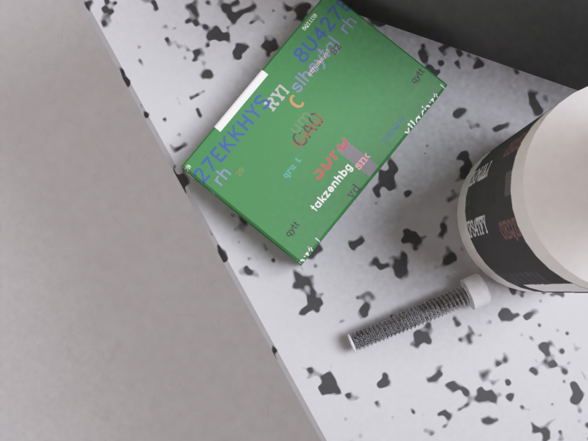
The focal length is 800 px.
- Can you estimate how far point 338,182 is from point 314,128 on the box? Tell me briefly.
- They're about 0.9in apart.
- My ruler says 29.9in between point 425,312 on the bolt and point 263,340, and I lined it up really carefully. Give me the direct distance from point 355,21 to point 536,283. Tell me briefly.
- Straight line: 4.5in.
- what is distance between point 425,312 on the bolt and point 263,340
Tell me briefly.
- That's given as 29.9in.
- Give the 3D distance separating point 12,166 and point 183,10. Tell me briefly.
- It comes to 32.1in.
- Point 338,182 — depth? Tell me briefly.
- The depth is 11.4in.
